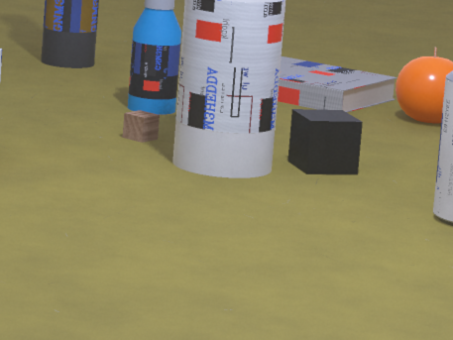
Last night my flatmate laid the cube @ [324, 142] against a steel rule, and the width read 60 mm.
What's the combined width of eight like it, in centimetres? 48 cm
